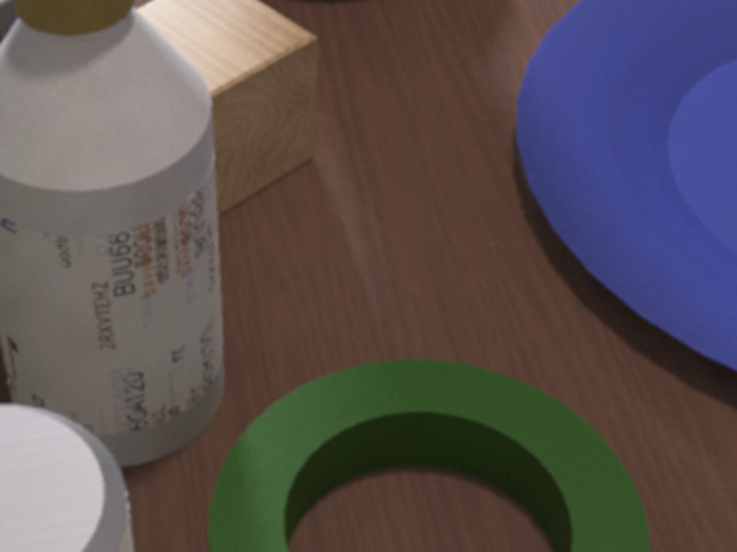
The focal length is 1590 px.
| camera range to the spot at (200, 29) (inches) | 20.8 |
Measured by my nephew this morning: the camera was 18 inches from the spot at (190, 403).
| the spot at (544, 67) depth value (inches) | 22.7 |
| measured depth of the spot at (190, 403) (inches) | 18 |
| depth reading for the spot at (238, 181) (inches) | 21 |
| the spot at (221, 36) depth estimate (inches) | 20.5 |
